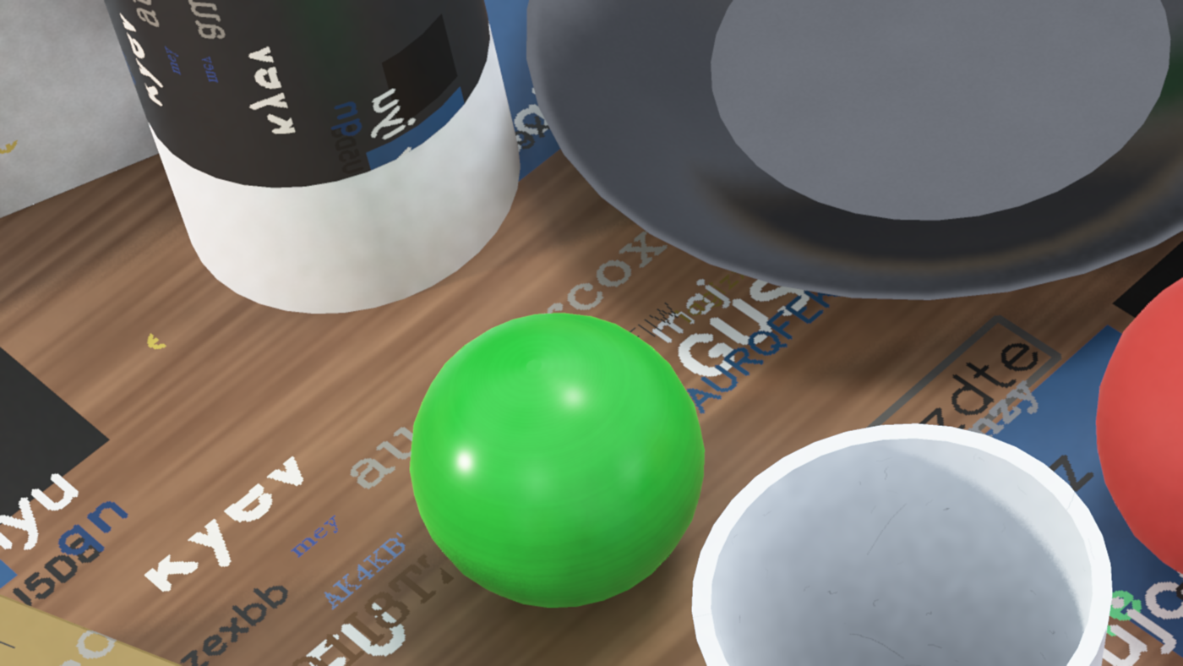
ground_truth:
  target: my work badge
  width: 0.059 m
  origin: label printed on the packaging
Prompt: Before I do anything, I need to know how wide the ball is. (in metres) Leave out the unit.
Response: 0.056

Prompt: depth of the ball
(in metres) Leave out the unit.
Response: 0.584

